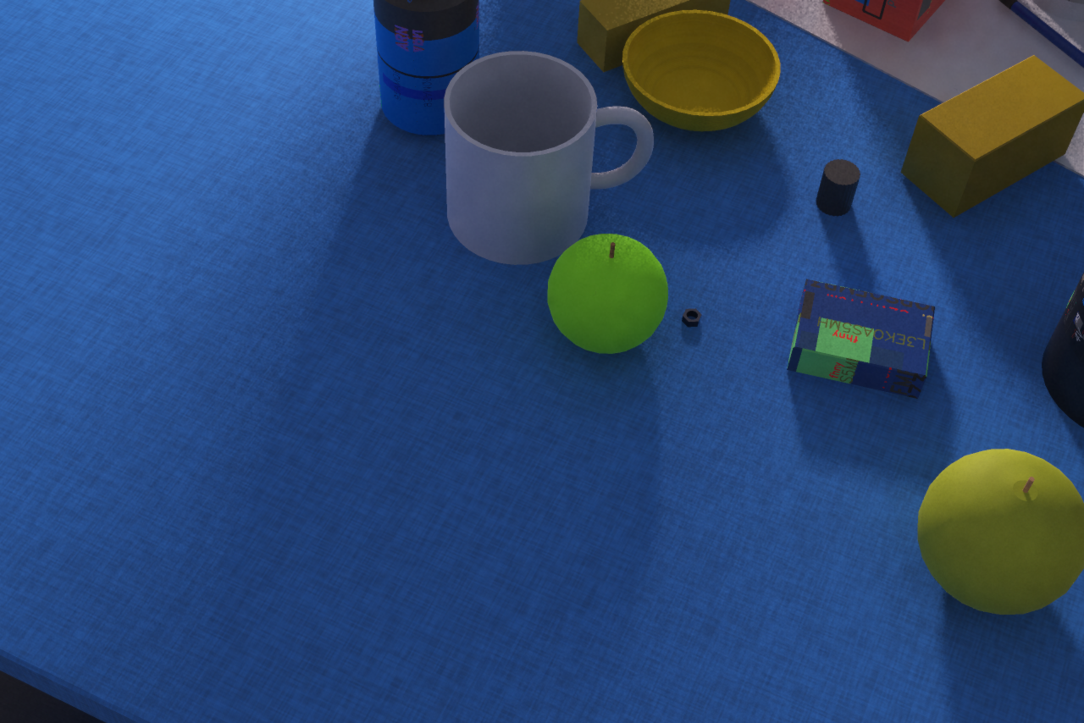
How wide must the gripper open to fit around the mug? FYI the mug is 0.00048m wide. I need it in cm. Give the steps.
0.00048m can't be right, so I'll go by the picture.
Distance ≈ 83.0 cm
Edge pixels: (445, 105), (588, 204)
Apparent size = √((588 - 445)² + (204 - 105)²) = 174 px
Focal length ≈ 1440 px
Physical size = distance × apparent size / focal length = 83.0 × 174 / 1440 = 10.0 cm
